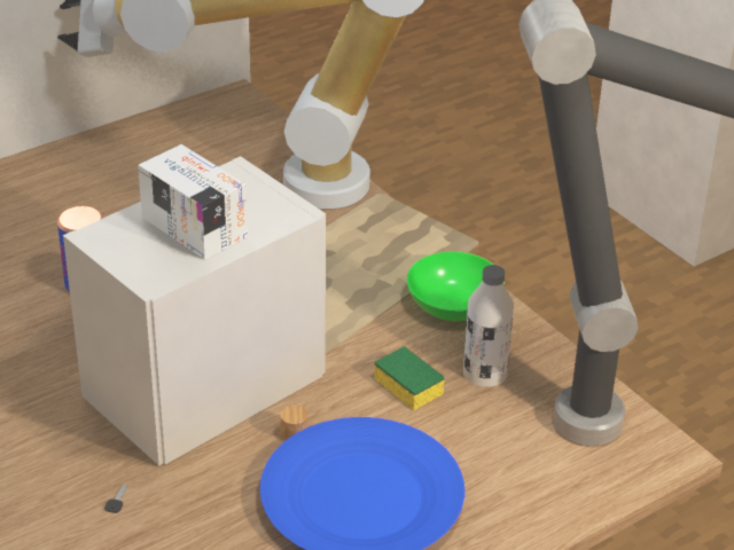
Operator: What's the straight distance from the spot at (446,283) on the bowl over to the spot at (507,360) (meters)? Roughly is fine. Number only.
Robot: 0.2
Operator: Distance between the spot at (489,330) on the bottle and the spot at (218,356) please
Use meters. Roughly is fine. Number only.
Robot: 0.4
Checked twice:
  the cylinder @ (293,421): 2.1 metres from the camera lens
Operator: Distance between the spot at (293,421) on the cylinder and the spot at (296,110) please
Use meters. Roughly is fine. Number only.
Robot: 0.6
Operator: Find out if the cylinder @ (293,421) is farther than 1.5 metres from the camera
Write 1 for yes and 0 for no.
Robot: 1
